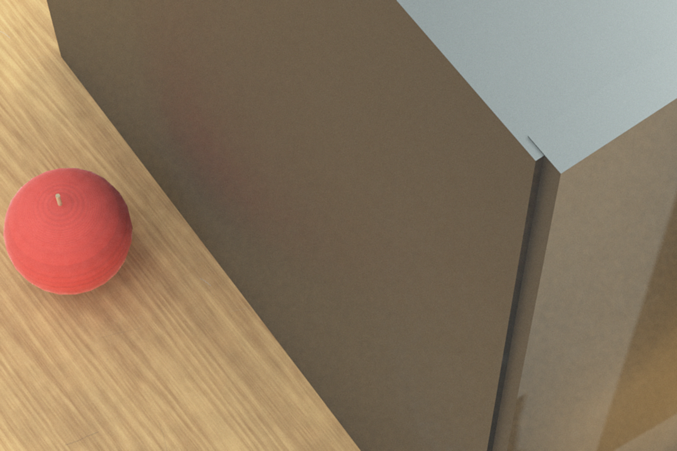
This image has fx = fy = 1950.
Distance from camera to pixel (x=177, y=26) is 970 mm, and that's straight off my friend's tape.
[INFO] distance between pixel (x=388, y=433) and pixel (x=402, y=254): 231 mm.
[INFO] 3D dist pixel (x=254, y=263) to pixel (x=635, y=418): 242 mm.
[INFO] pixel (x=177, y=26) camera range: 970 mm.
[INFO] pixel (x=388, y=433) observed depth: 1061 mm.
